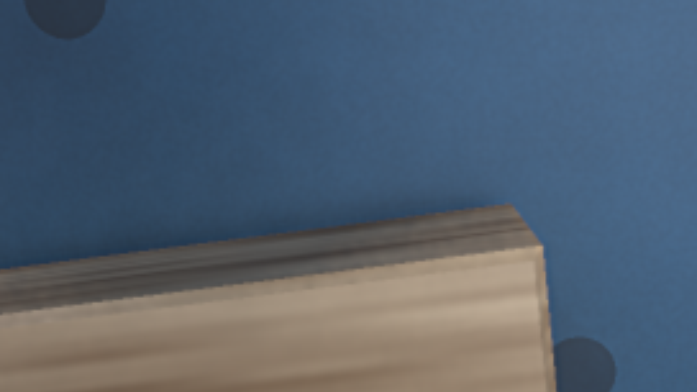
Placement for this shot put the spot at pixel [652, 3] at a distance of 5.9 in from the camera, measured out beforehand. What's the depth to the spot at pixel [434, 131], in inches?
~6.1 in

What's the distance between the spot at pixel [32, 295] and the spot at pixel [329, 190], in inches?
~1.9 in

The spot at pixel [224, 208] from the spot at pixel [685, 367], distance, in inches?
~3.1 in

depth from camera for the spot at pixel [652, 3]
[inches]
5.9 in

